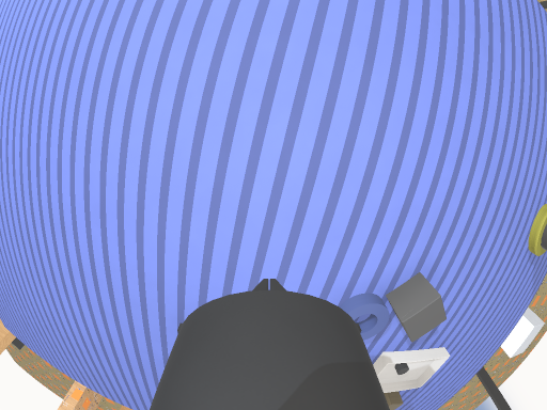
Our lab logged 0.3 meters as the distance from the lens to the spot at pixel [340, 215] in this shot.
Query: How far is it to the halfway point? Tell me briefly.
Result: It works out to 0.15 meters.
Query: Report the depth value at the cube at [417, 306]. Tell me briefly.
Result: The camera is 0.278 meters from the cube at [417, 306].
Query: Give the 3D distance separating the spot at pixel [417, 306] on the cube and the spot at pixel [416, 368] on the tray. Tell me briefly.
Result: I get 0.324 meters.
